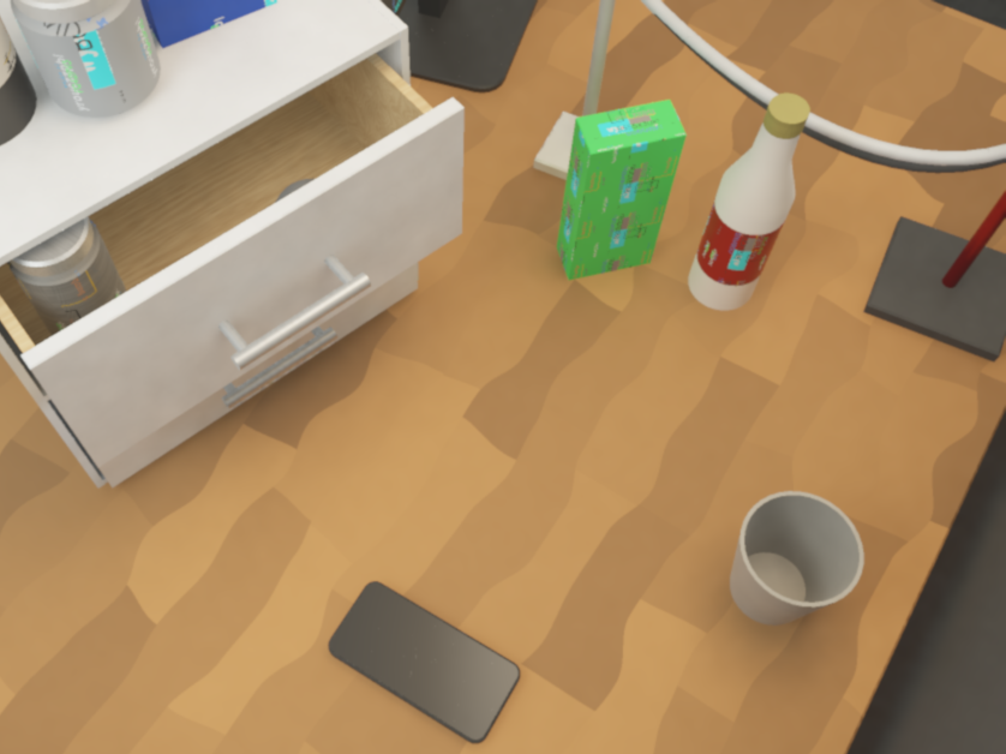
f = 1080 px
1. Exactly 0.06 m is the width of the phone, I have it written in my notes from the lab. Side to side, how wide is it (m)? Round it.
0.06 m
